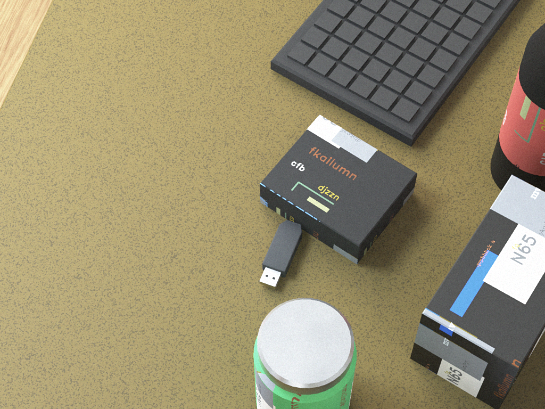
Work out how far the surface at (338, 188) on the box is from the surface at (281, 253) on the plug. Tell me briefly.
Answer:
Looks like 62 millimetres.
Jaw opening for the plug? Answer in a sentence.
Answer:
I'd say 18 millimetres.
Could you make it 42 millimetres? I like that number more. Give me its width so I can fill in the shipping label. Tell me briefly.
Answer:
Close to 18 millimetres.
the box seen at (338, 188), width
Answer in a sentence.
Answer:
It's about 90 millimetres across.
